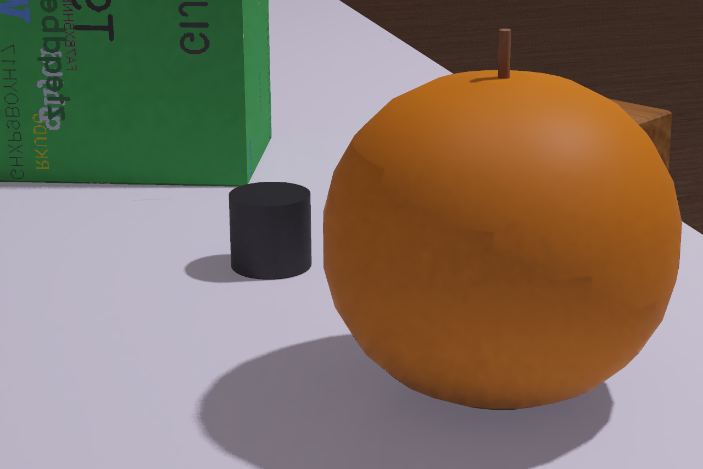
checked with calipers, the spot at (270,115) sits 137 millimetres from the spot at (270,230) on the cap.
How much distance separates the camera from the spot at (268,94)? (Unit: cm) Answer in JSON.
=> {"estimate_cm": 54.6}
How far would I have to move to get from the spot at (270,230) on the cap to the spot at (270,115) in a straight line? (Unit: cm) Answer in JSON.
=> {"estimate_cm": 13.7}
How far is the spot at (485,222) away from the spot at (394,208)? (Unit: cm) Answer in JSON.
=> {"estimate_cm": 1.9}
